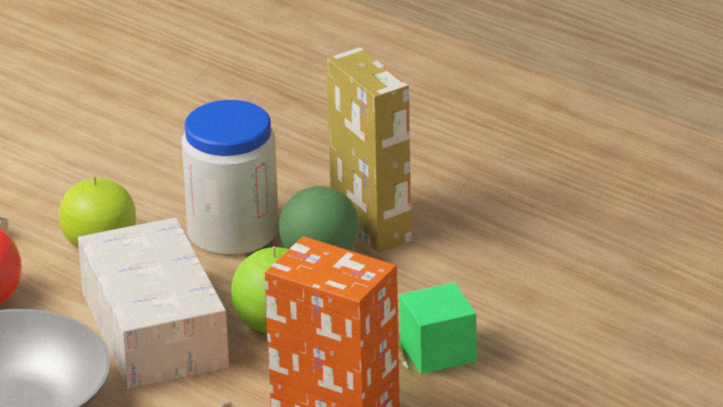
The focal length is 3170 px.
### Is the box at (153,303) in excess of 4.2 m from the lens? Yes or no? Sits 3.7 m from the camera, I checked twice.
no

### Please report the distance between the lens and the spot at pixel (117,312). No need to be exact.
approximately 3.7 m

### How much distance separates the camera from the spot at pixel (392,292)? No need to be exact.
approximately 3.5 m

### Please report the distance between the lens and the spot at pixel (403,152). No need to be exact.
approximately 3.9 m

